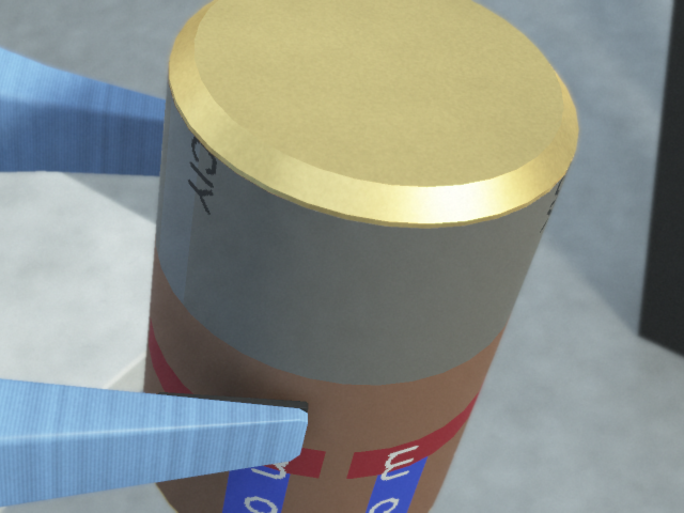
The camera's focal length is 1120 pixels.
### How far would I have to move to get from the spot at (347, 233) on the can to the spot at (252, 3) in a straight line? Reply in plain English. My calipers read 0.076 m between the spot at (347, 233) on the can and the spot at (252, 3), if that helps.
You said it's 0.076 m.

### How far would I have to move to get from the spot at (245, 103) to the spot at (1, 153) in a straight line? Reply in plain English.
It comes to 0.131 m.

